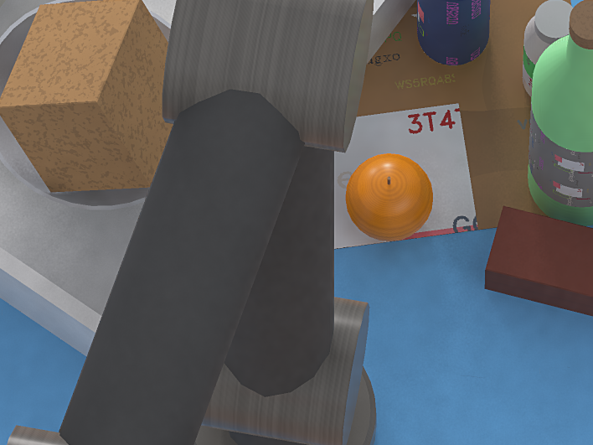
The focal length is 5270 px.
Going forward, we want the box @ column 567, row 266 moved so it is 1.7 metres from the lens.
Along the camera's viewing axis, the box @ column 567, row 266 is 3.78 metres out.
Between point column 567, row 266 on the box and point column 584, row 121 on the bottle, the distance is 0.16 metres.
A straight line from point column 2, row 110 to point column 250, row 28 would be 0.56 metres long.
